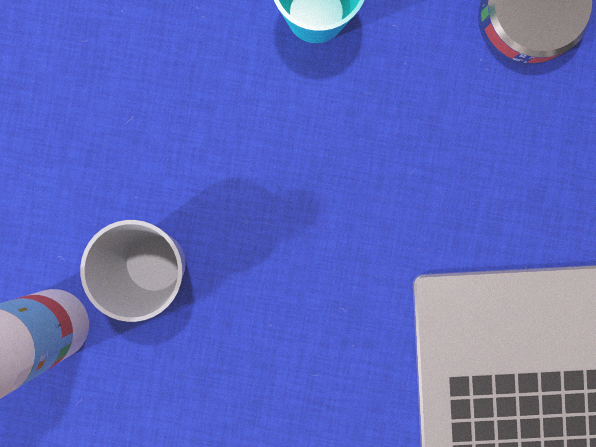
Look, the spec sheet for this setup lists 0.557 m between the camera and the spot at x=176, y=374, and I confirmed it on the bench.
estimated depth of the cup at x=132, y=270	0.552 m.
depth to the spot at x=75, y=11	0.553 m.
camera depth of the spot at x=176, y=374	0.557 m.
